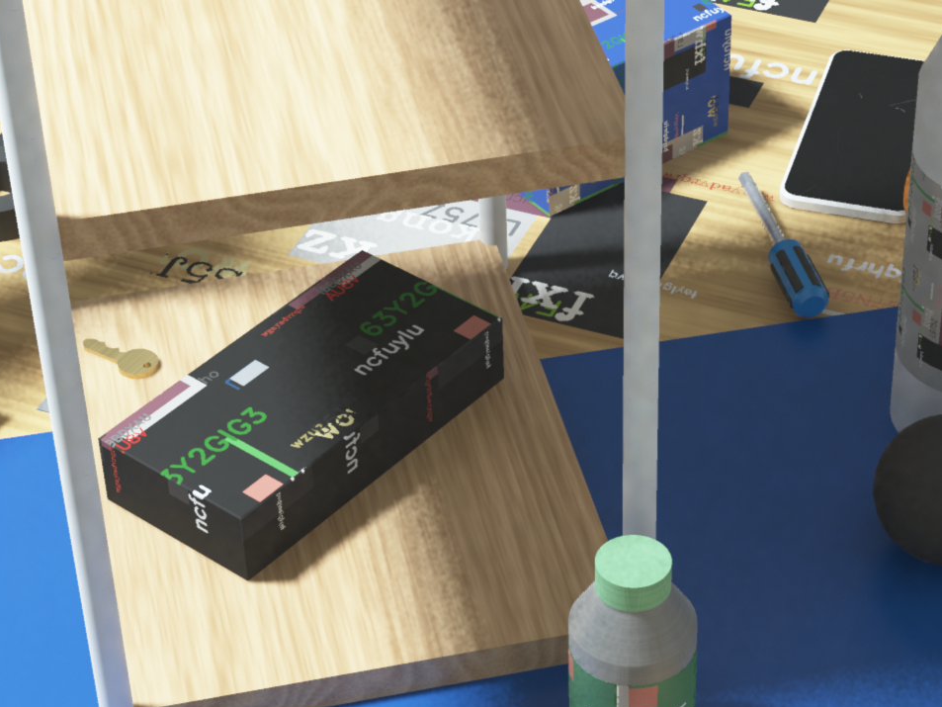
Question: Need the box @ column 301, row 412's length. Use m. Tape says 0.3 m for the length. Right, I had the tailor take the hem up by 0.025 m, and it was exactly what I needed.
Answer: 0.3 m

